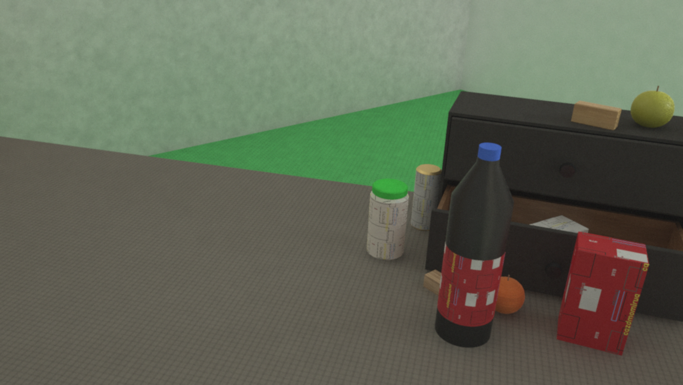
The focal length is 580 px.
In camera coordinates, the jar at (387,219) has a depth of 107 cm.
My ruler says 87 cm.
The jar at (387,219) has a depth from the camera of 87 cm.
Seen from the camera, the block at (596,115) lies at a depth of 84 cm.
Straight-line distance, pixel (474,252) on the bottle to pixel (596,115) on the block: 33 cm.
